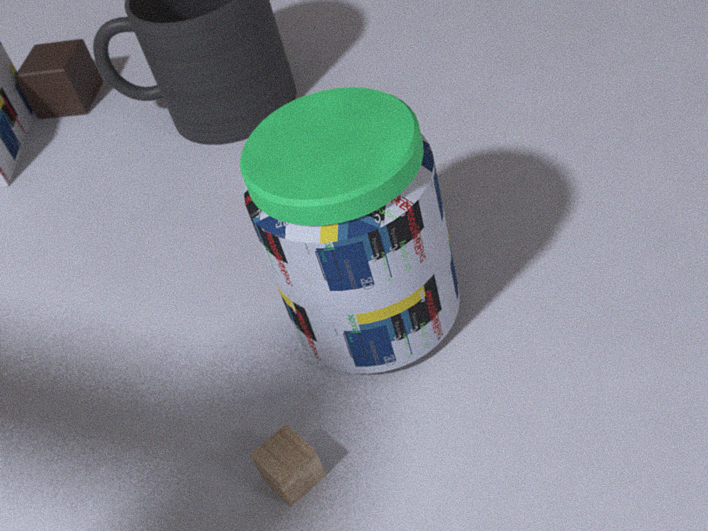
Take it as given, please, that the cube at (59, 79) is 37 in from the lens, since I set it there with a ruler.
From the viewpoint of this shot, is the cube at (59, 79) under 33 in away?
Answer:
No
